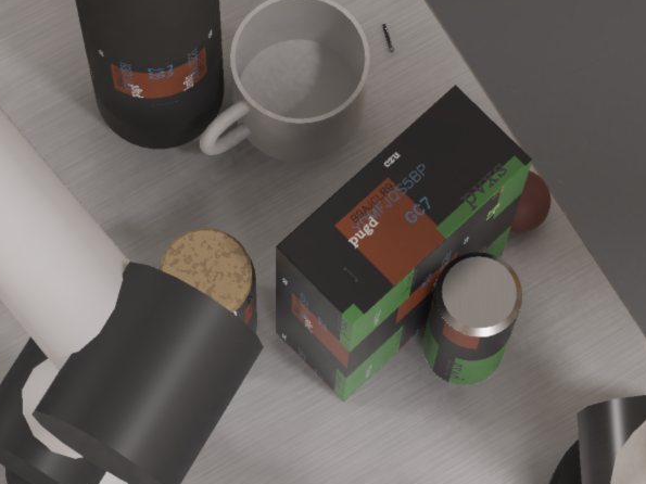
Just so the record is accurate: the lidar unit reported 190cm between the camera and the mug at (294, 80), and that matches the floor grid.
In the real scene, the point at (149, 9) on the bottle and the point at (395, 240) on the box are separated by 23.2cm, point to point.
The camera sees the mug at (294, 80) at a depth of 190cm.
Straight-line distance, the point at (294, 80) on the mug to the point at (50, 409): 64.1cm.
